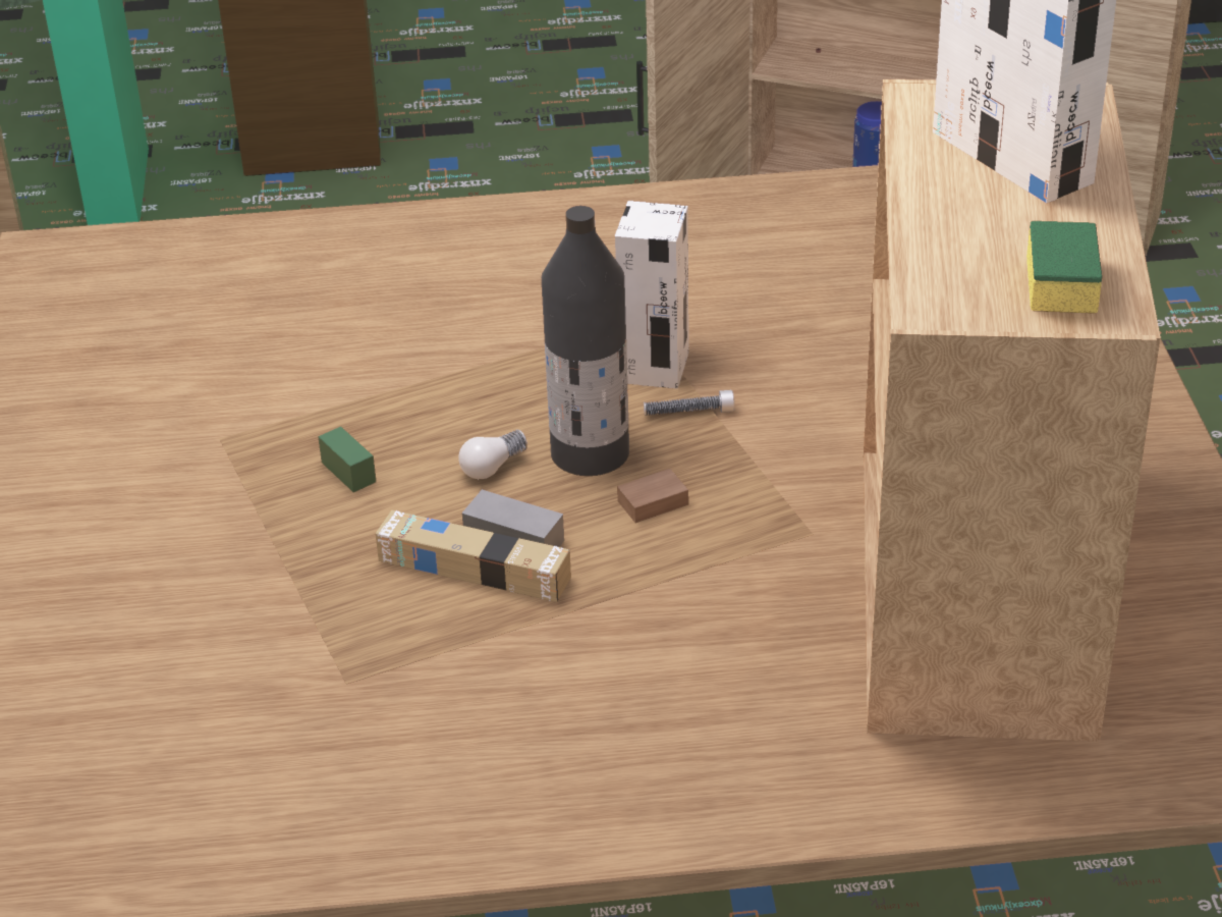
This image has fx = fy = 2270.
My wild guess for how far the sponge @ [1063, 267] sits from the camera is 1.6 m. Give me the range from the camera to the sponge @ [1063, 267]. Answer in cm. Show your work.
True size ≈ 6.0 cm
Endpoints: (1028, 266), (1100, 266)
Size in pixels = 1100 − 1028 = 72 px
Depth = focal length × true size ÷ size in pixels = 2270 × 6.0 ÷ 72 = 189.2 cm
